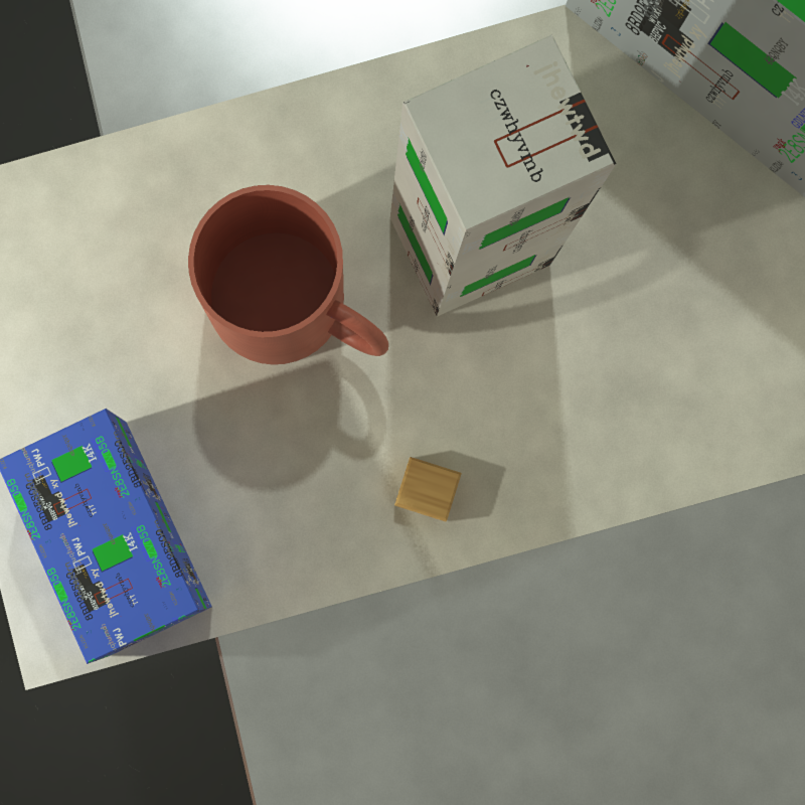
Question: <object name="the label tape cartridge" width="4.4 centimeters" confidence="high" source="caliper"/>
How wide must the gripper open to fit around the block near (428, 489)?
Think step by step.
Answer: Depth ≈ 86.0 cm
Endpoints: (402, 481), (452, 497)
Size in pixels = √((452 - 402)² + (497 - 481)²) = 52 px
Focal length ≈ 1470 px
Physical size = depth · size in pixels / focal length = 86.0 · 52 / 1470 = 3.0 cm
